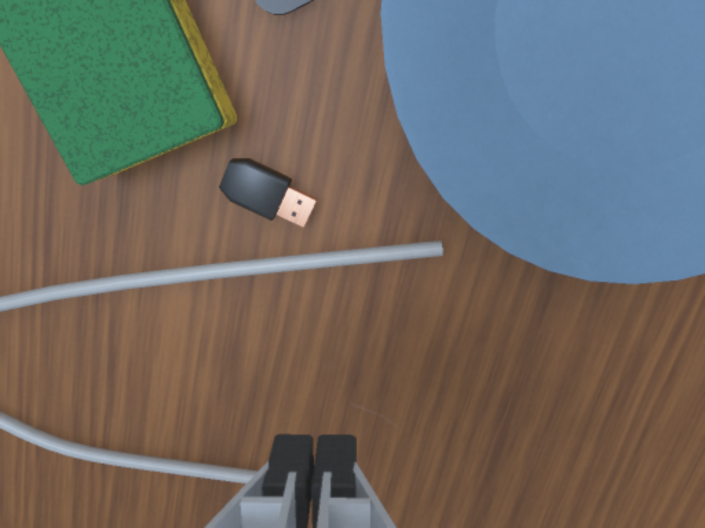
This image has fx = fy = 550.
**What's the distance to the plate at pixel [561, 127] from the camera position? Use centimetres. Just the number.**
20.5

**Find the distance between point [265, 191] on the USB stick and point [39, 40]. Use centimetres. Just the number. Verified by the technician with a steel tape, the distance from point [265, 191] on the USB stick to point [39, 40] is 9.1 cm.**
9.1

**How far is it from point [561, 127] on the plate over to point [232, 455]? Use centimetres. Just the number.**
21.1

